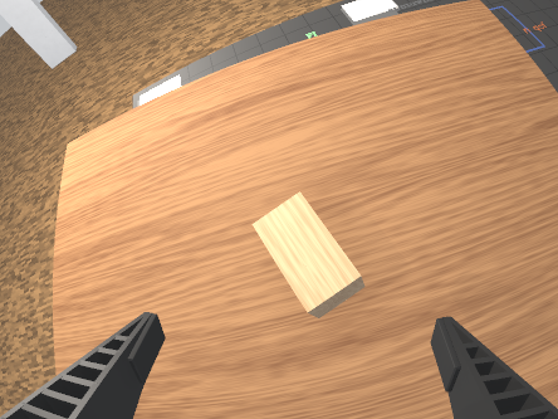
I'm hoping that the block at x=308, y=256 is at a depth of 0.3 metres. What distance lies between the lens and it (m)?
0.233 metres
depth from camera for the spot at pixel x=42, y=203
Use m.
1.555 metres
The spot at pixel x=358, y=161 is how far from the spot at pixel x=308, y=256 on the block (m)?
0.104 metres
